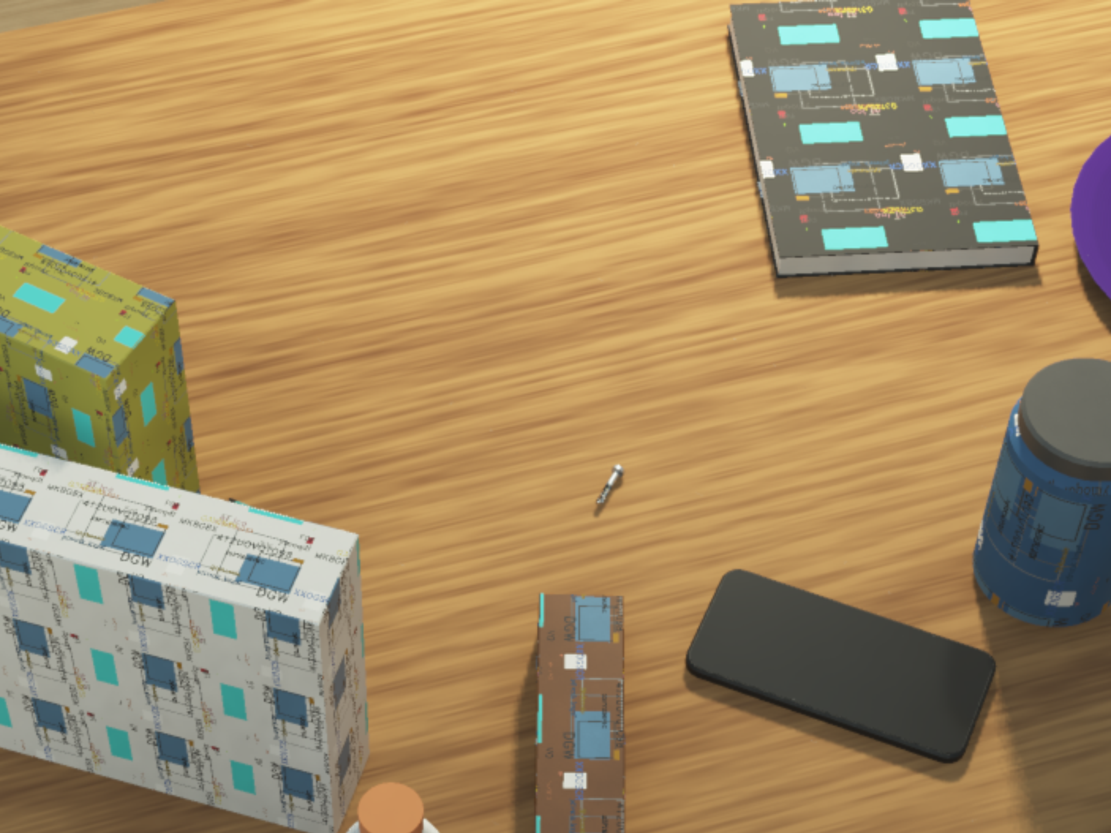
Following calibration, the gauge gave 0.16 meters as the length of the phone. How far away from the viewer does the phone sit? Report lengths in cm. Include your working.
Physical size = 16.0 cm (as stated)
Edge pixels: (704, 616), (979, 712)
Apparent size = √((979 − 704)² + (712 − 616)²) = 291 px
Focal length ≈ 2510 px
Depth = focal length × physical size / apparent size = 2510 × 16.0 / 291 = 138.0 cm
